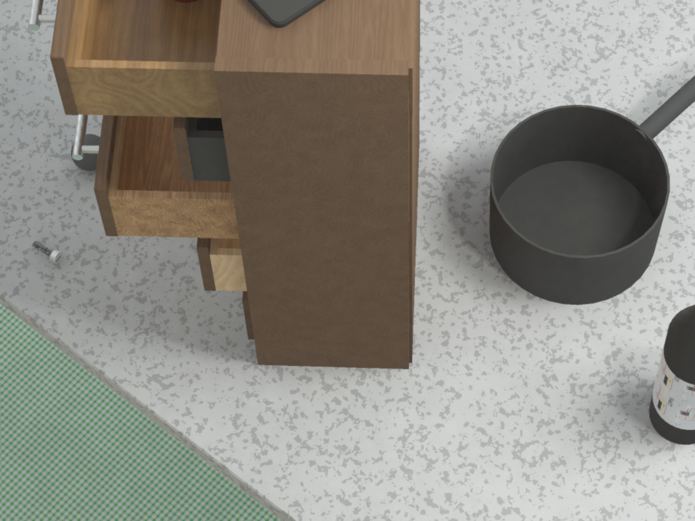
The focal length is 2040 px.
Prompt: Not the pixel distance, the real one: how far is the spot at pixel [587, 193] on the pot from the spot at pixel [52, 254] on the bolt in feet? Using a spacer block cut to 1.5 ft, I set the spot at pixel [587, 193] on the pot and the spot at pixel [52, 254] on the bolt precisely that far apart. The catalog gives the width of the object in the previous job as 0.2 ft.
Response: 1.5 ft

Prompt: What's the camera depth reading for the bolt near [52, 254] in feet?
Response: about 5.6 ft

